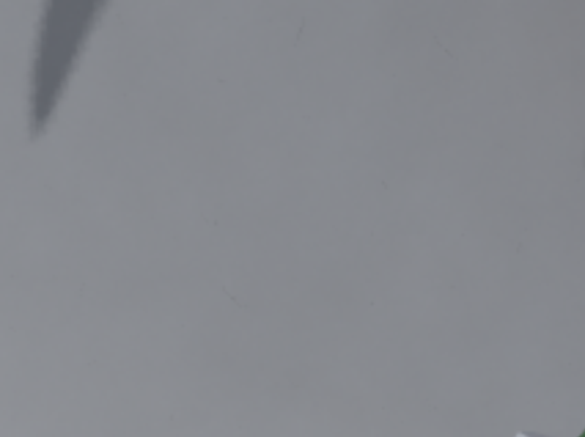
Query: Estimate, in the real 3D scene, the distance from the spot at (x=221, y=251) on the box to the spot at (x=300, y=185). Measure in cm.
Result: 1.9 cm
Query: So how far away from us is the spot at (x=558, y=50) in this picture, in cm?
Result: 13.5 cm
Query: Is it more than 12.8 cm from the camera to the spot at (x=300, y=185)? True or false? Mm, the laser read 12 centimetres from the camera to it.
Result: False
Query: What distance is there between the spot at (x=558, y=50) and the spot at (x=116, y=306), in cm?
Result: 9.2 cm
